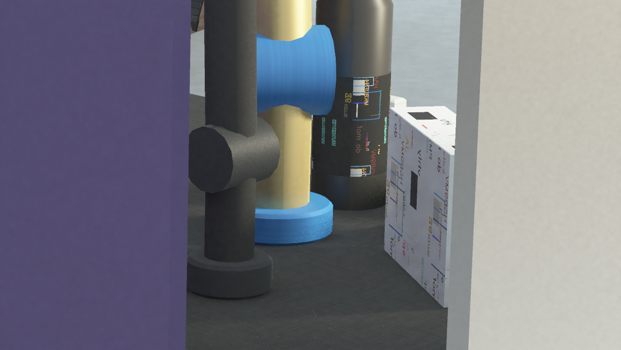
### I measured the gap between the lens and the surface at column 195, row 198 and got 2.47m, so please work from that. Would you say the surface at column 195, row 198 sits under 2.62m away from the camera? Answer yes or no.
yes

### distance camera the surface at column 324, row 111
2.31m

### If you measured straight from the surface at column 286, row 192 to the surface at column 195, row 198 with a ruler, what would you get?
0.18m

